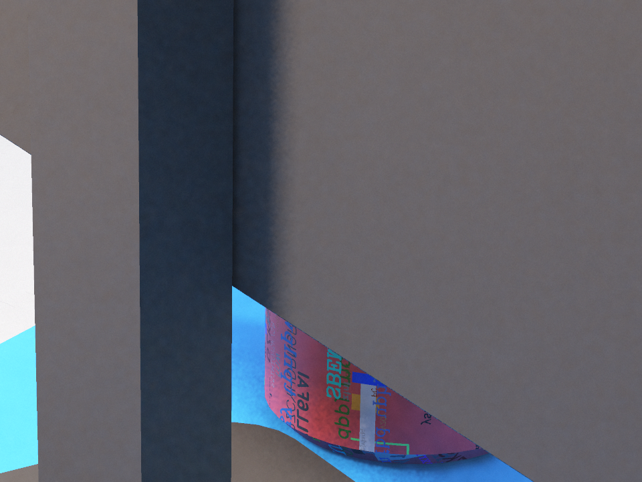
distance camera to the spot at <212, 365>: 67.5 centimetres.
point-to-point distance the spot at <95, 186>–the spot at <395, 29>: 10.7 centimetres.
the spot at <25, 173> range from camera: 284.2 centimetres.
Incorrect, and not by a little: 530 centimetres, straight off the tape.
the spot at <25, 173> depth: 530 centimetres.
